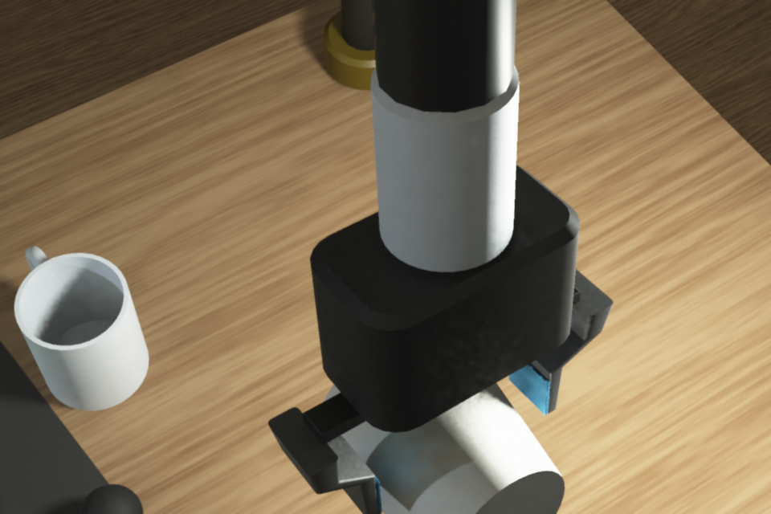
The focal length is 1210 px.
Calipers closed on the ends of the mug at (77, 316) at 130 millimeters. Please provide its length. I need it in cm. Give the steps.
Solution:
Actual span ≈ 13.0 cm, as given
There's nothing to calculate: the length is 13.0 cm.
